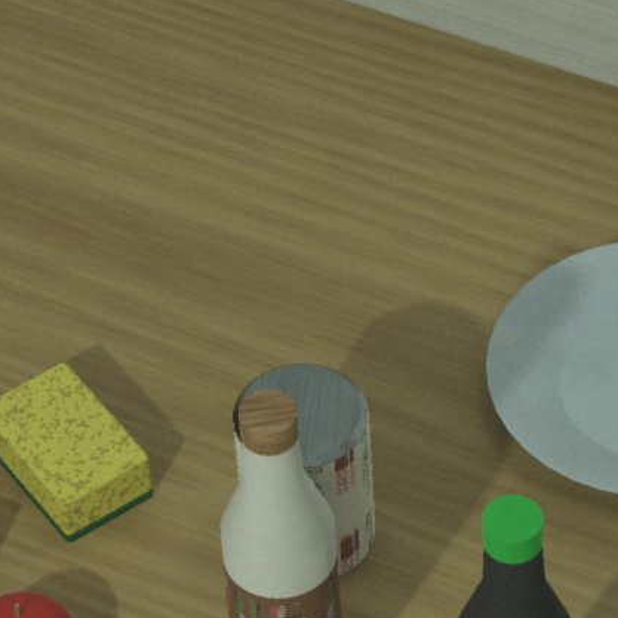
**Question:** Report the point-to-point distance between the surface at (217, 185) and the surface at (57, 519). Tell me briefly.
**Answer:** That's roughly 0.28 m.

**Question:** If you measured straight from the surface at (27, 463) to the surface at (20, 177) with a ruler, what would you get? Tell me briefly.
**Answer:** Roughly 0.26 m.

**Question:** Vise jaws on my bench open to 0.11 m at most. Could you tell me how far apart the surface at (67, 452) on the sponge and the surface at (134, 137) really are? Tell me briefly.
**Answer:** Approximately 0.28 m.

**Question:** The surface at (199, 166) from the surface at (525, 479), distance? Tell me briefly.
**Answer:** It comes to 0.32 m.

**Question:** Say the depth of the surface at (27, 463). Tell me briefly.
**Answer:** It's 2.32 m away.

